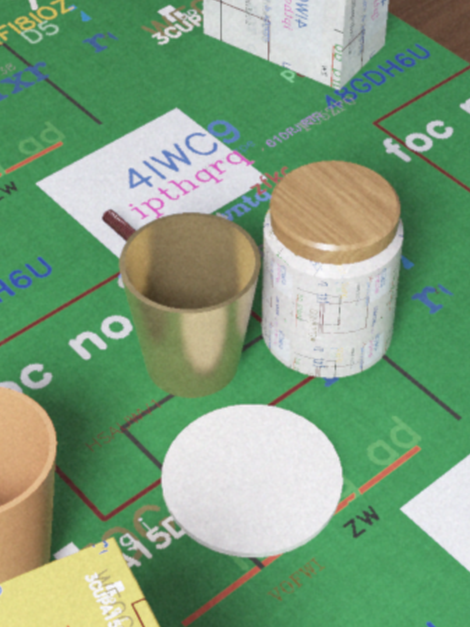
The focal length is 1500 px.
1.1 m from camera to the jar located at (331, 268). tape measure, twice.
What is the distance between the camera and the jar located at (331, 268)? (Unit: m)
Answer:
1.1 m
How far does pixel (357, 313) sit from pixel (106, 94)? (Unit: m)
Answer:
0.42 m
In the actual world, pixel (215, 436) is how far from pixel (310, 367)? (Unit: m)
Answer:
0.09 m
